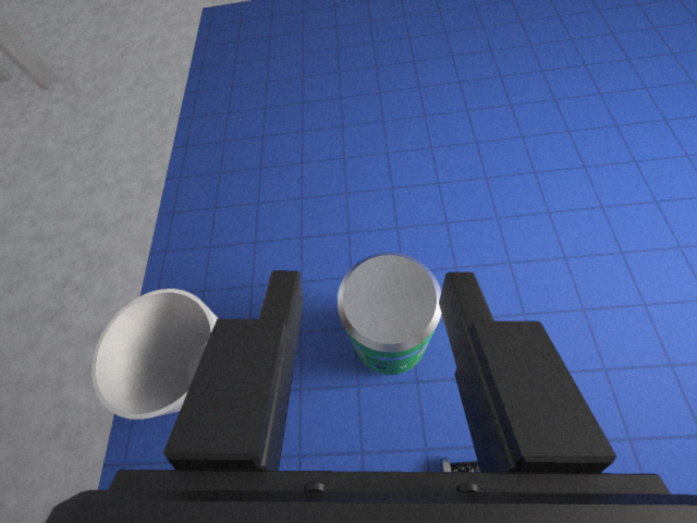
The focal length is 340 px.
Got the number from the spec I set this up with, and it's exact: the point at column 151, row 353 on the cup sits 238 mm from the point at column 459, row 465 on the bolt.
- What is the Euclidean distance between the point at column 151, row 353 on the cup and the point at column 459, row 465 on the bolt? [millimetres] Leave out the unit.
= 238
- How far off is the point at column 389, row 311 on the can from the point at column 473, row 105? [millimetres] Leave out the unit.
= 311
